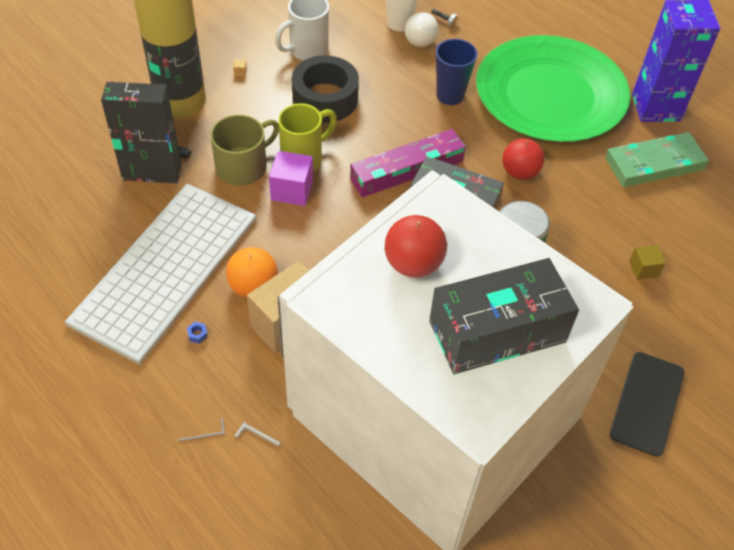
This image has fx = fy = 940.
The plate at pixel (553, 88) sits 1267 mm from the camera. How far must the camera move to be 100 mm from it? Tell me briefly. That would be 1167 mm.
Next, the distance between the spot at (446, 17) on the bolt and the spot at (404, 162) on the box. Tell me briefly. Straight line: 303 mm.
